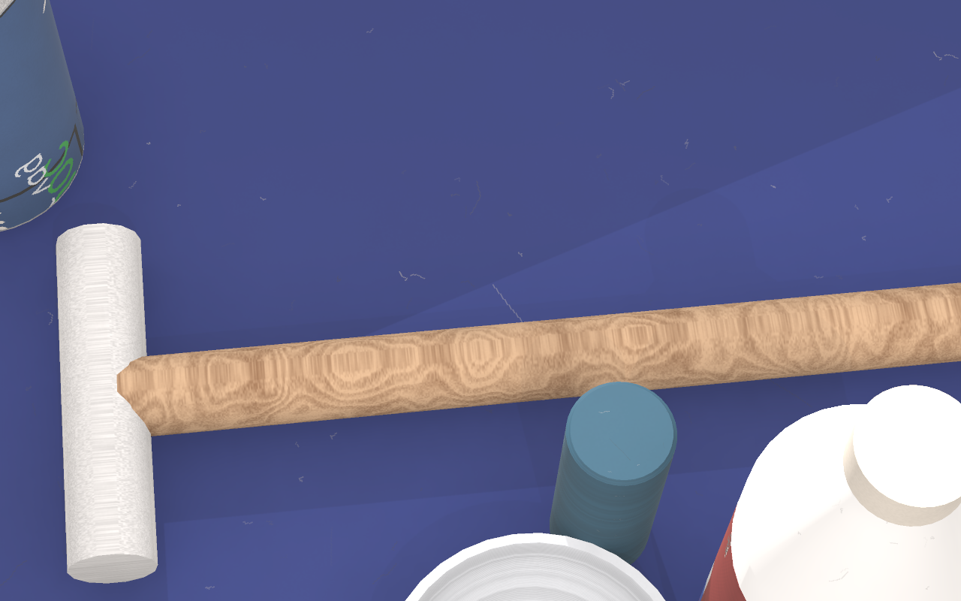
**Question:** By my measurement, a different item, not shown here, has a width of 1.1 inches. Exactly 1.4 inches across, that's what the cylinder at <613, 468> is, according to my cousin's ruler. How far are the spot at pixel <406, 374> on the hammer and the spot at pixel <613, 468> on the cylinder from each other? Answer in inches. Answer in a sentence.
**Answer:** Measured in 3D, the distance from the spot at pixel <406, 374> on the hammer to the spot at pixel <613, 468> on the cylinder is 4.4 inches.

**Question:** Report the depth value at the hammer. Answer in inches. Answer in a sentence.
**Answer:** The camera sees the hammer at a depth of 31.4 inches.

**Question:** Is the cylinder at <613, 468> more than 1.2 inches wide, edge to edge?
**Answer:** yes

